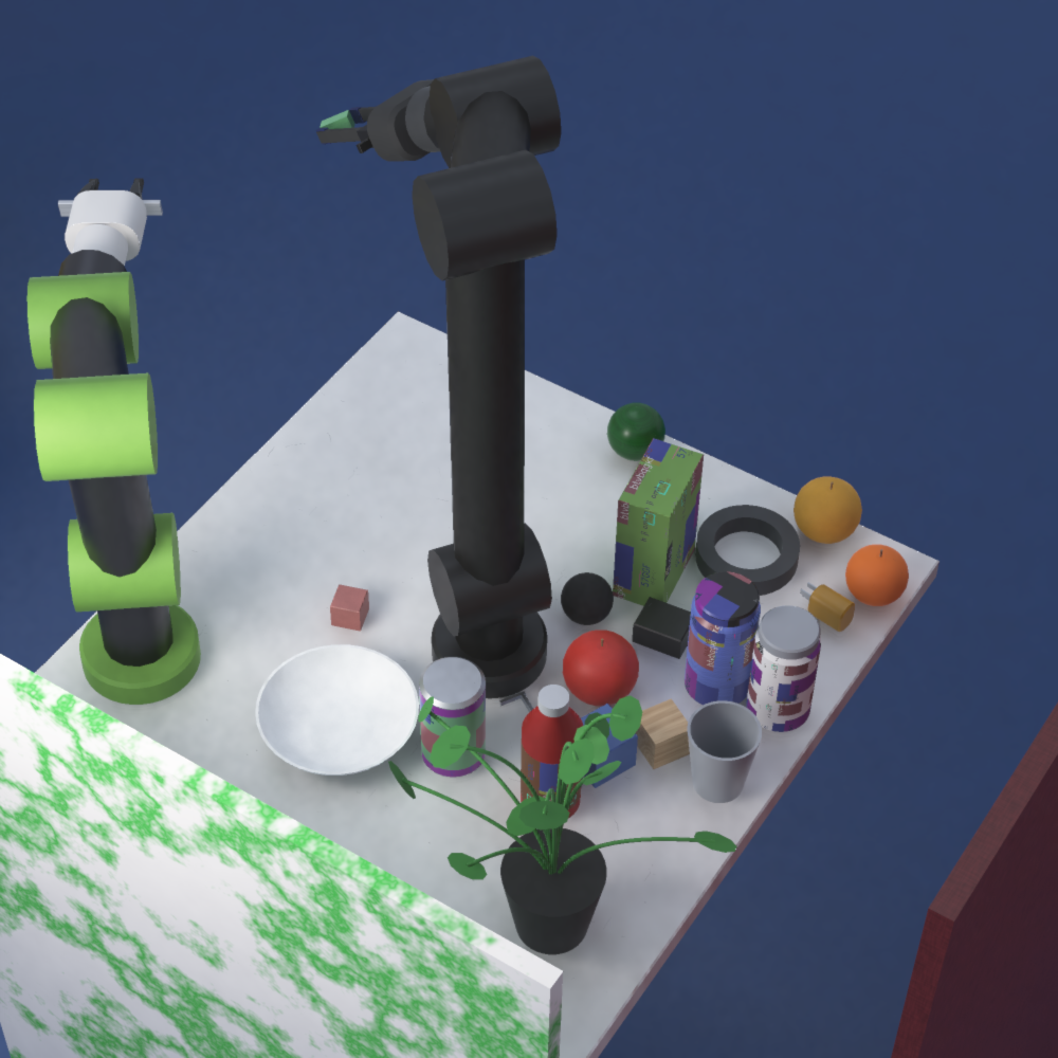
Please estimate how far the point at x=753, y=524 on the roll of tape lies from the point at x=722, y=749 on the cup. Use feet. 1.1
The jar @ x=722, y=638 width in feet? 0.2
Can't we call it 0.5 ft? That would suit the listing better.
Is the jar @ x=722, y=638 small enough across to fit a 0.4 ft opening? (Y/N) Y
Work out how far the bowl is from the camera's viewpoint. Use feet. 8.1
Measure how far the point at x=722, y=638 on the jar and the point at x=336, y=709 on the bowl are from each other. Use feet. 1.3
